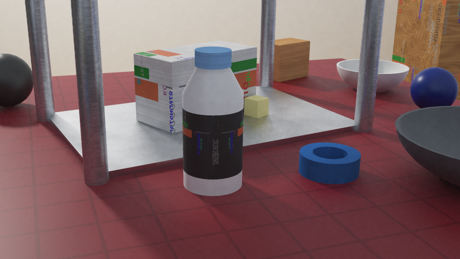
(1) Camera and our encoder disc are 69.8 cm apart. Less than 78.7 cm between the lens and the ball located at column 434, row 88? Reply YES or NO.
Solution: YES.
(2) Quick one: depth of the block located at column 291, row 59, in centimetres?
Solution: 84.9 cm.
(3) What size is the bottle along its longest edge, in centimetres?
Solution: 12.3 cm.
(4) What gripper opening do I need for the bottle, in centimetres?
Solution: 5 cm.
